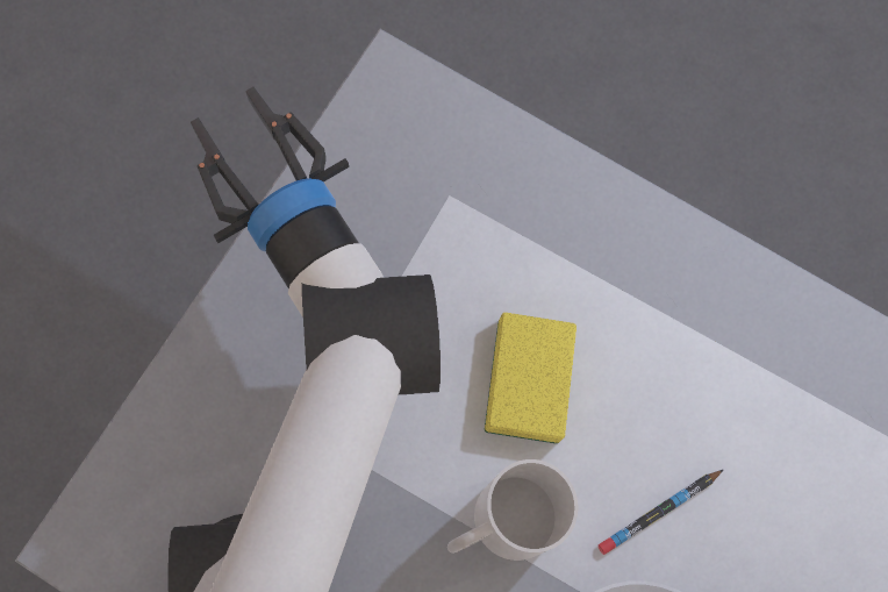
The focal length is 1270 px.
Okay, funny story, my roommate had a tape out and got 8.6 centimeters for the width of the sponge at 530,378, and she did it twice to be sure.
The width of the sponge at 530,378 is 8.6 centimeters.
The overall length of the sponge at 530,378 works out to 13.4 centimeters.
